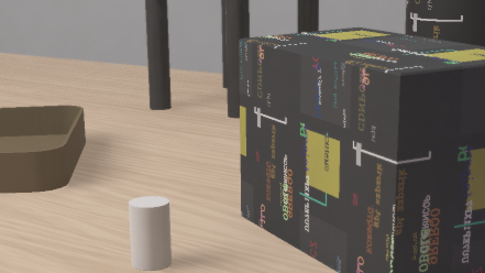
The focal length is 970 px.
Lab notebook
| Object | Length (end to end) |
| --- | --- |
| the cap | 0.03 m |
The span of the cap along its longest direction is 0.03 m.
